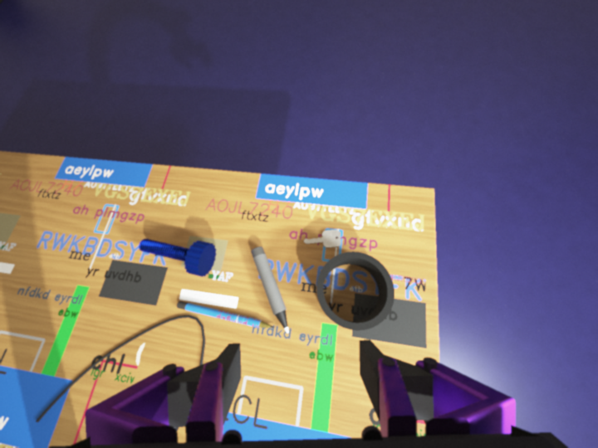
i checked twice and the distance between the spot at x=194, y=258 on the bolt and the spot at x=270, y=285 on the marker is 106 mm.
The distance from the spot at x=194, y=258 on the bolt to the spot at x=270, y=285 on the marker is 106 mm.
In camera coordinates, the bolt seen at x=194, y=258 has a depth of 330 mm.
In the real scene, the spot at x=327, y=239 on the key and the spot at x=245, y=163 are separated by 991 mm, point to point.
